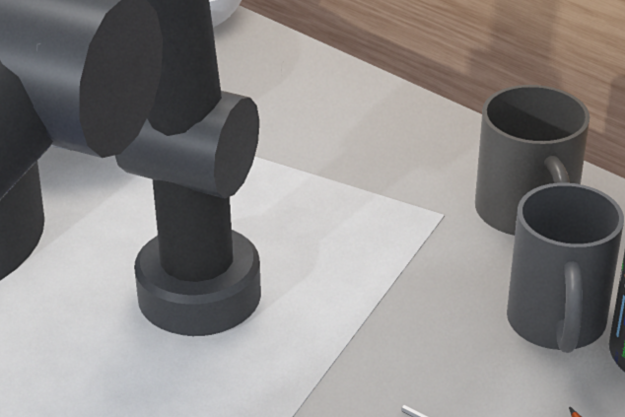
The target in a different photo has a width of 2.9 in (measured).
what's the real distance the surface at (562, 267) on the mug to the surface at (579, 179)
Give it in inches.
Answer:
around 5.5 in
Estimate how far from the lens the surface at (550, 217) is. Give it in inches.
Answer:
around 35.6 in
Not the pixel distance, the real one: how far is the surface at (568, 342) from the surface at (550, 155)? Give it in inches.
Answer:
around 6.1 in
